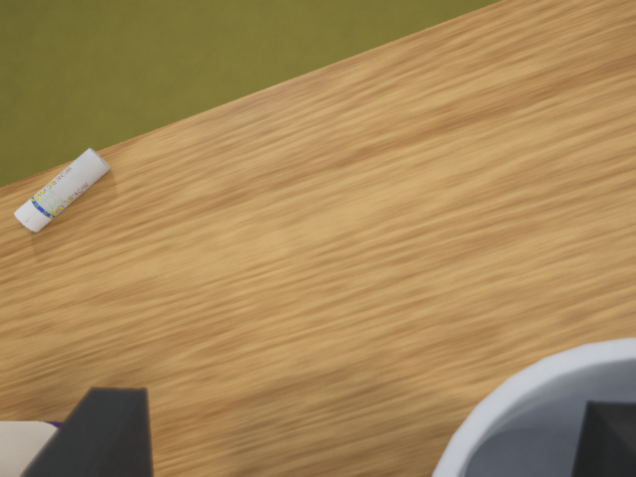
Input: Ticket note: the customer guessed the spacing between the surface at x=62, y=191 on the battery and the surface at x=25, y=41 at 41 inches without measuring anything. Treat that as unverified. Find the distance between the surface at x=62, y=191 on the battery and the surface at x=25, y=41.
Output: That's roughly 51.8 inches.
